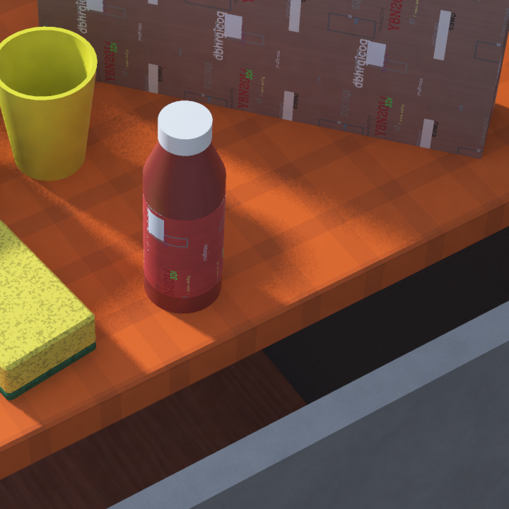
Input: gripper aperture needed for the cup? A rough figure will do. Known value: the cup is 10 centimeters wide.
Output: 10 centimeters
